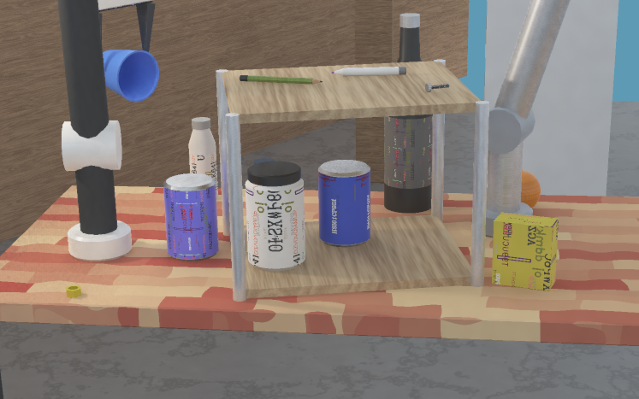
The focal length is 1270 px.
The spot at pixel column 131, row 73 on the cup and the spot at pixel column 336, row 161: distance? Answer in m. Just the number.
0.57

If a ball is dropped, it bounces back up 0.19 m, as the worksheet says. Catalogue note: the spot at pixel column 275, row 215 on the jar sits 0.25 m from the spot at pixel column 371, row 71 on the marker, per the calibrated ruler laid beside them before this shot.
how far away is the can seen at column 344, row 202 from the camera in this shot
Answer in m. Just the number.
1.77

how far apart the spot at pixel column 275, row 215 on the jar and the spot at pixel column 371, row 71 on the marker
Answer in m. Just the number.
0.25

